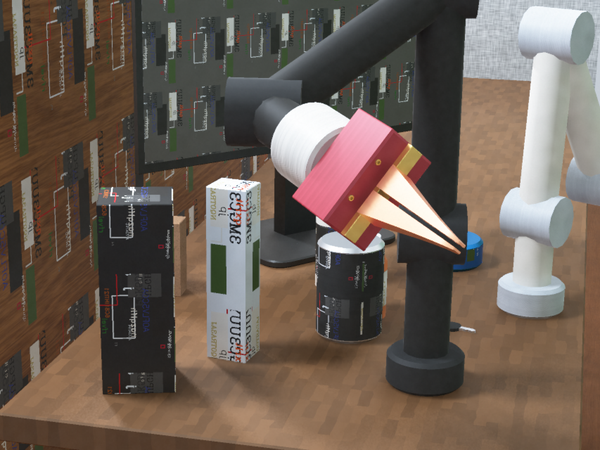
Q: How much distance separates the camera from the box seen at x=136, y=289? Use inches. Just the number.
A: 46.9
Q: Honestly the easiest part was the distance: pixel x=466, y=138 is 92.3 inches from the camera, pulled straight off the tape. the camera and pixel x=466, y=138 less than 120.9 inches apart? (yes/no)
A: yes
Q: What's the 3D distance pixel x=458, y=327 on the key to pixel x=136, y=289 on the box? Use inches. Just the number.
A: 15.7
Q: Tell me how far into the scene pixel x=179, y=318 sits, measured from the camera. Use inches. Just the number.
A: 55.9
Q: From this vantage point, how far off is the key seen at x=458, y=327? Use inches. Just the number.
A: 55.1
